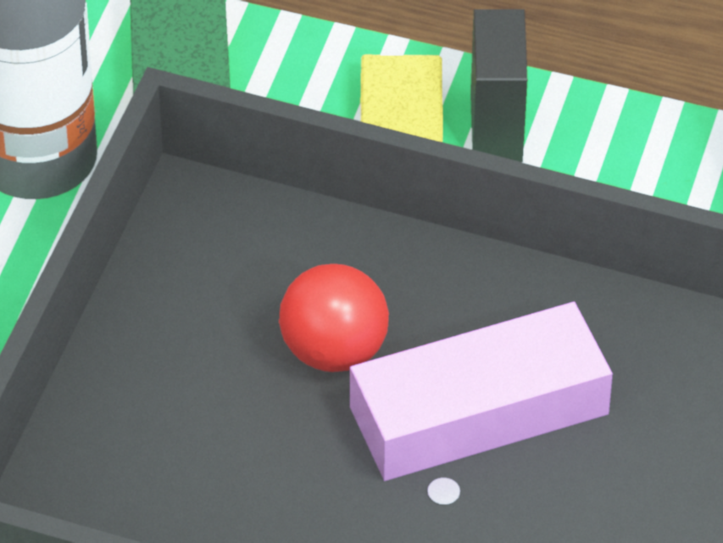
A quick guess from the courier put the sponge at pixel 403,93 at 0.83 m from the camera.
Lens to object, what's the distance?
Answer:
about 2.65 m
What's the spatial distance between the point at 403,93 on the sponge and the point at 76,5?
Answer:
about 0.27 m
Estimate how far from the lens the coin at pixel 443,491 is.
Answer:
about 2.45 m
